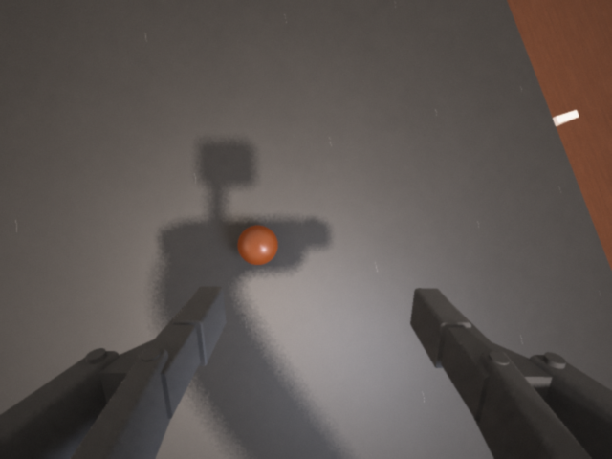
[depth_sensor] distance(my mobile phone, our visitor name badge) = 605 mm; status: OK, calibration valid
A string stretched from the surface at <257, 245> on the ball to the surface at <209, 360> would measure 136 mm.
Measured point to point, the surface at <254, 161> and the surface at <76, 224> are 194 mm apart.
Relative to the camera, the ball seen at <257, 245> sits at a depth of 284 mm.
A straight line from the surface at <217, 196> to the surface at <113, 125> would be 131 mm long.
